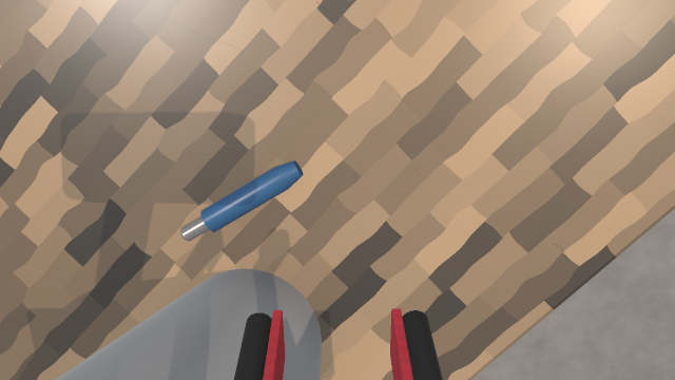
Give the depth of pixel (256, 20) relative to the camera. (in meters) 0.189 meters
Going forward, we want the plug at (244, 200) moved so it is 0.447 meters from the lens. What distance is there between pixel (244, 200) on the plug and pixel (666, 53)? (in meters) 0.145 meters
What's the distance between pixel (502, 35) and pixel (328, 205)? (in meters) 0.081 meters
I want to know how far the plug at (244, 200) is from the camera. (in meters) 0.193 meters
